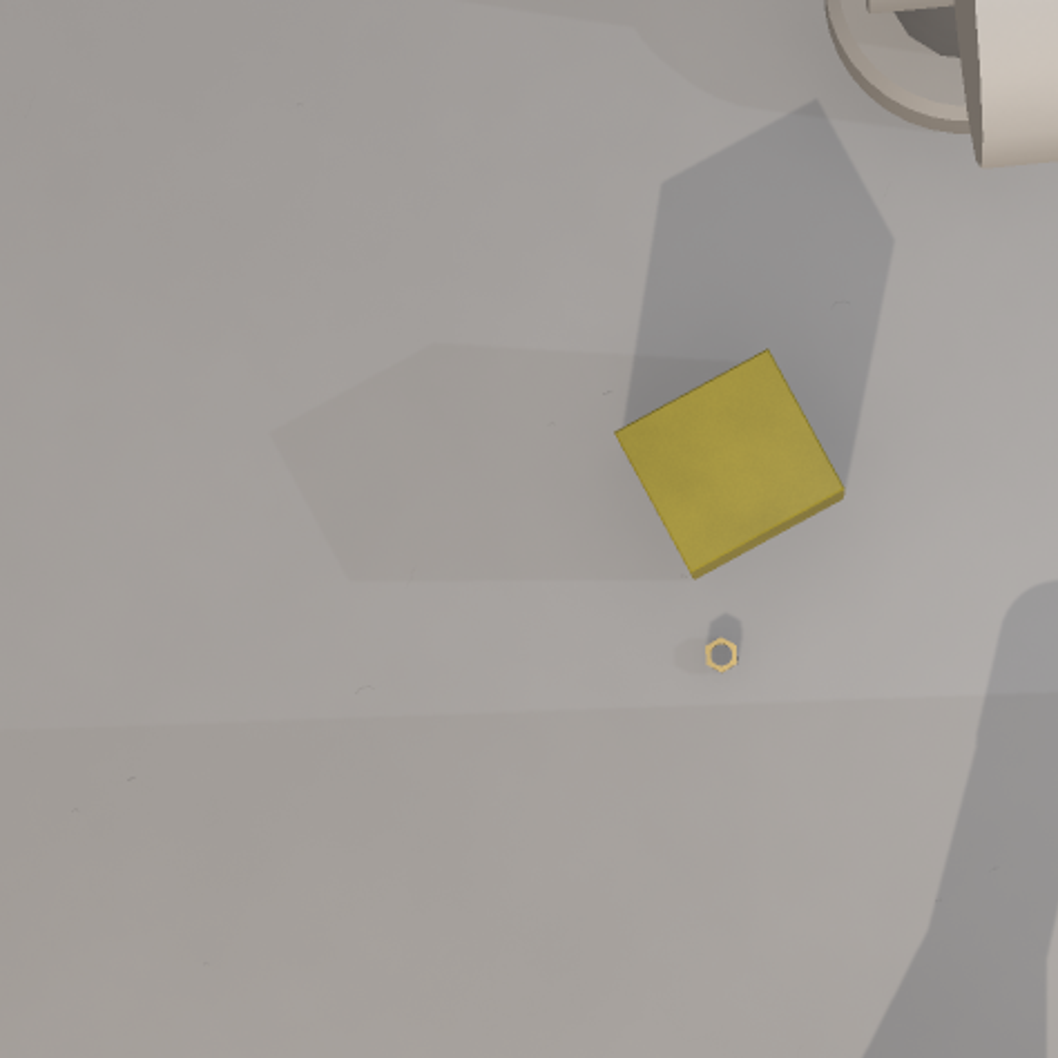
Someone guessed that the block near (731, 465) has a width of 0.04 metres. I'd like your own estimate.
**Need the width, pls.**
Roughly 0.05 metres

